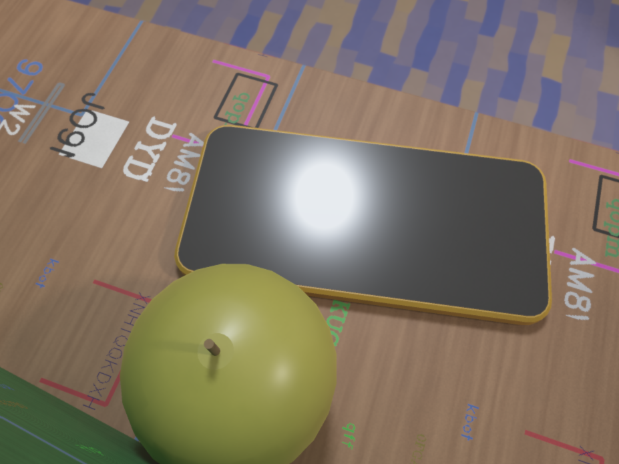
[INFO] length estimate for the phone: 151 mm.
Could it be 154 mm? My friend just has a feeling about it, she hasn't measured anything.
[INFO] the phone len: 151 mm.
